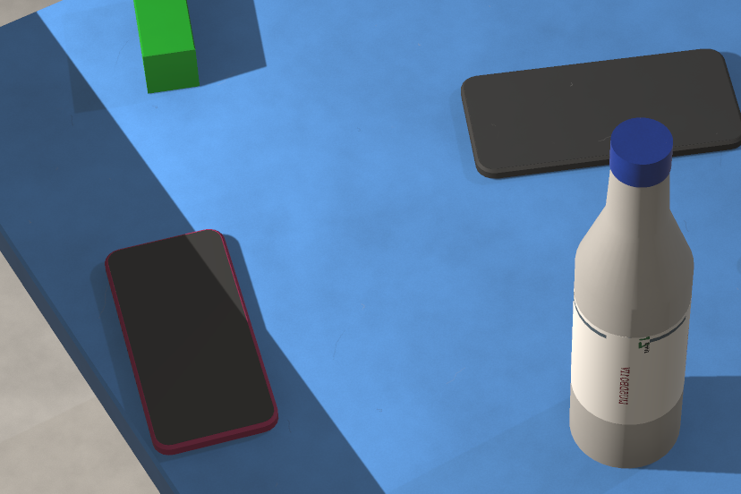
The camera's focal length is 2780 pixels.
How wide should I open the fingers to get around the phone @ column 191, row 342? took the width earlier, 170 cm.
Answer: About 7 cm, going by the photo. Is 170 cm a typo?
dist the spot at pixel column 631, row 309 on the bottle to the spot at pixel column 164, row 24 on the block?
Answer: Around 41 cm.
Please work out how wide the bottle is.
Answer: 6 cm wide.
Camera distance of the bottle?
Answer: Maybe 138 cm.
